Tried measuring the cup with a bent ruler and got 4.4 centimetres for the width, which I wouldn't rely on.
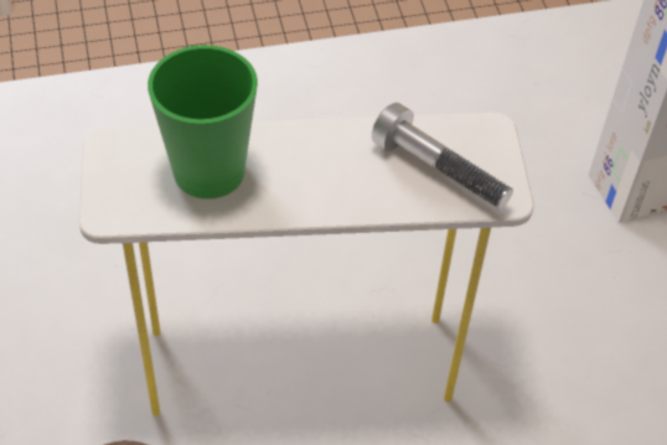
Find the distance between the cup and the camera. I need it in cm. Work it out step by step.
True span: about 5.8 cm
Edges: (155, 114), (250, 128)
Span in pixels = sqrt((250 - 155)^2 + (128 - 114)^2) = 96 px
Focal length: about 1190 px
Distance = focal length * true span / span in pixels = 1190 * 5.8 / 96 = 71.9 cm
